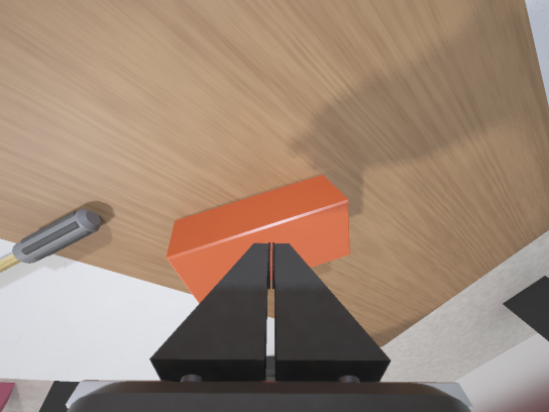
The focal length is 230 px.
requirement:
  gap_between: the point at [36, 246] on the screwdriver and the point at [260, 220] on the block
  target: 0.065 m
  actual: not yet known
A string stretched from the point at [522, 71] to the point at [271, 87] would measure 0.193 m.
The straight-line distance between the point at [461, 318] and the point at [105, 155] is 2.847 m.
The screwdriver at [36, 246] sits 0.142 m from the camera.
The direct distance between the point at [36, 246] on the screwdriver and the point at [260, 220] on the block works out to 0.144 m.
